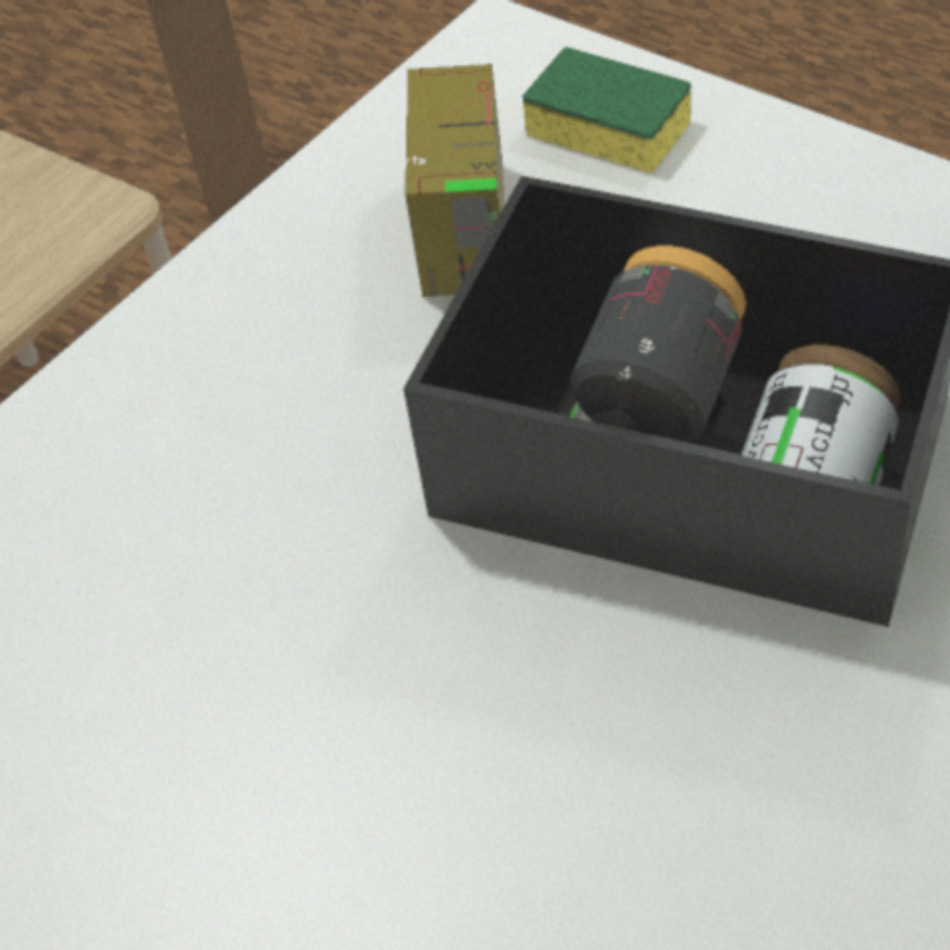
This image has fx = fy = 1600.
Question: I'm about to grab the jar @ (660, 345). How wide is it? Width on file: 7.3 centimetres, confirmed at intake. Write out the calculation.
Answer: Physical size ≈ 7.3 cm (given)
Answer: 7.3 cm
